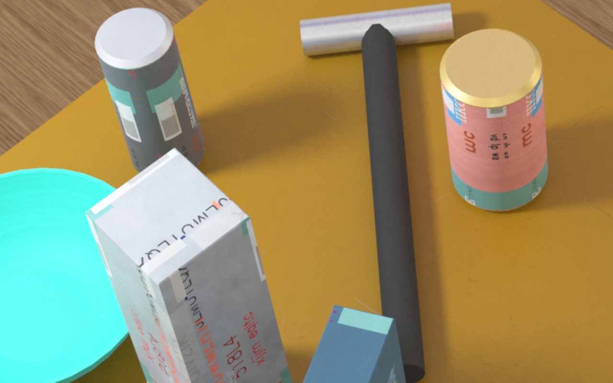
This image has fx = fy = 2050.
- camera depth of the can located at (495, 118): 132cm
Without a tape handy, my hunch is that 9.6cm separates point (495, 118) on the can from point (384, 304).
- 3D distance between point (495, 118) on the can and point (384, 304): 14.2cm
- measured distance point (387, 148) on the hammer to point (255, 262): 25.4cm
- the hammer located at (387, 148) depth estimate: 141.8cm
